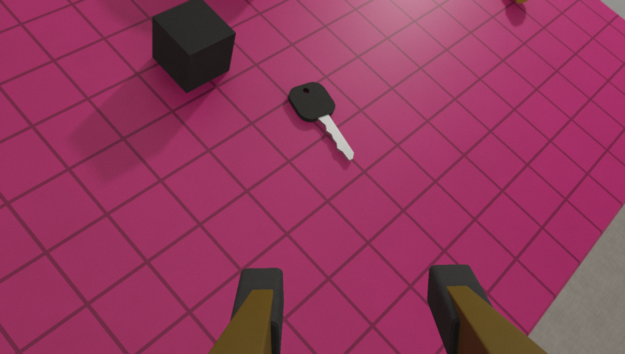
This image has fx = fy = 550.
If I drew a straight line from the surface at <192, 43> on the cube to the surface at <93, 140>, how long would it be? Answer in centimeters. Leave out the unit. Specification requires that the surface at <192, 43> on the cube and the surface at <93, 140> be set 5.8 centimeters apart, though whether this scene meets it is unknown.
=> 6.8
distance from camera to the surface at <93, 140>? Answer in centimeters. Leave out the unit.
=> 26.7
